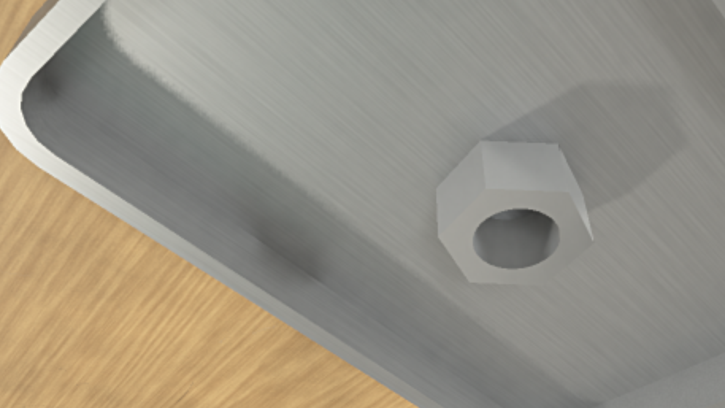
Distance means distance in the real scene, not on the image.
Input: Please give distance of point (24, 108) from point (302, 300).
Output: 10.2 cm.
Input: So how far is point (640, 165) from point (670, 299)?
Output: 6.5 cm.
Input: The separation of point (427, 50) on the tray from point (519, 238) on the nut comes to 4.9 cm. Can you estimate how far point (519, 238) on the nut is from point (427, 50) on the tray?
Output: 4.9 cm.
